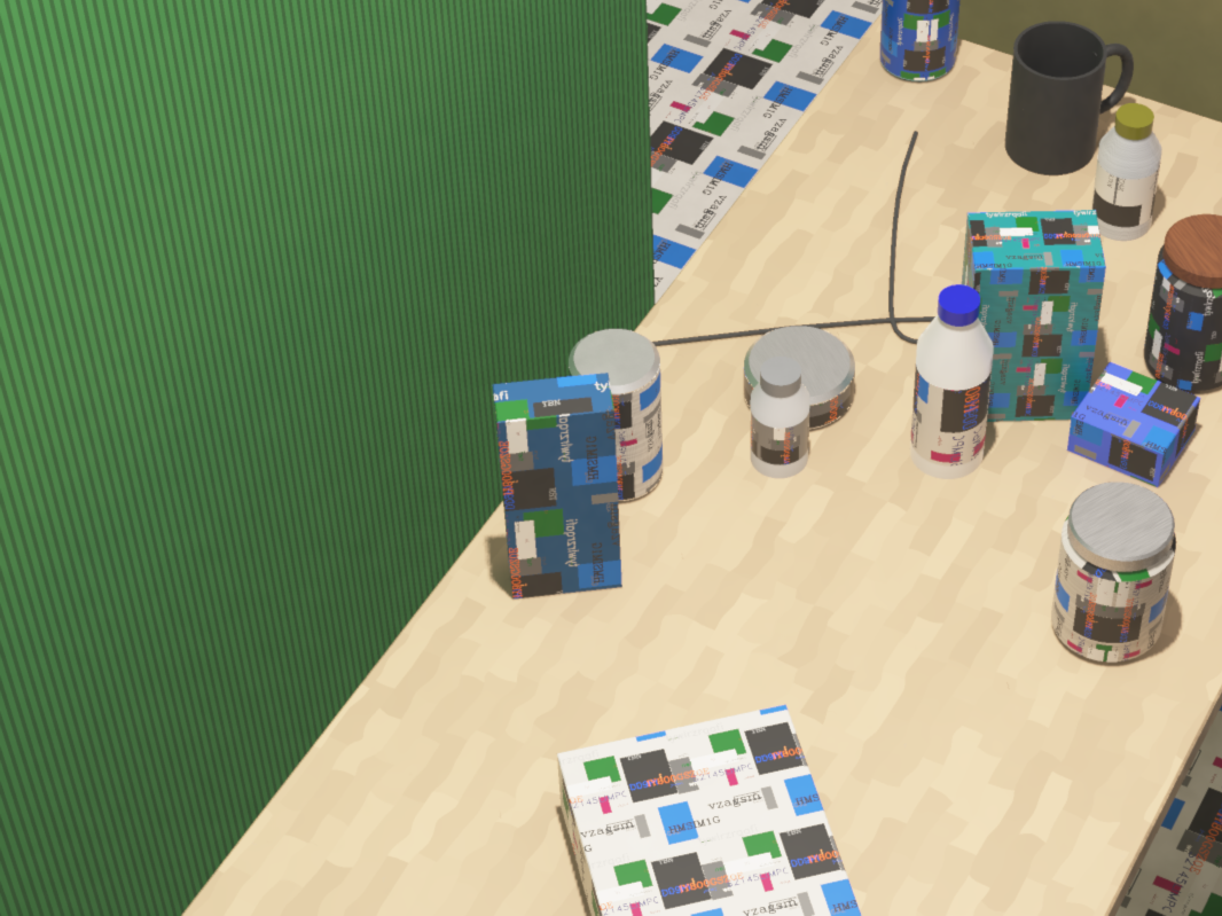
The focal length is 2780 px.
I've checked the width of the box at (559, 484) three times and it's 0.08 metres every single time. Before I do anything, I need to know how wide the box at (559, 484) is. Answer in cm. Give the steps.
Physical size ≈ 8.0 cm (given)
No estimate is needed, so the answer is 8.0 cm.
